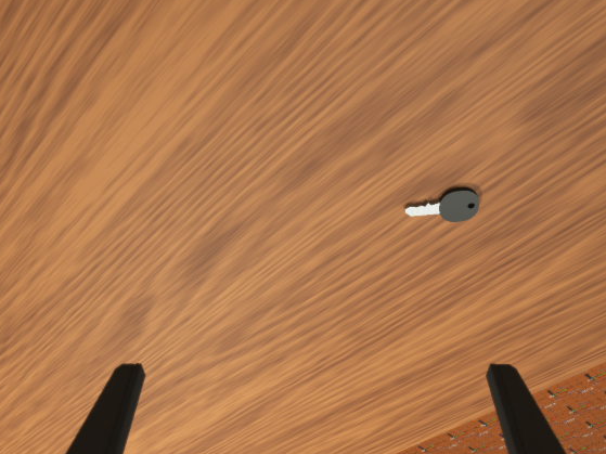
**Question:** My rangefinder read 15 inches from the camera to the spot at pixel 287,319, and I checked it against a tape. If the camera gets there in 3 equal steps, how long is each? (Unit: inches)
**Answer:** That comes to 5 inches.

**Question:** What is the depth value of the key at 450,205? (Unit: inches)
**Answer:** Depth: 12 inches.

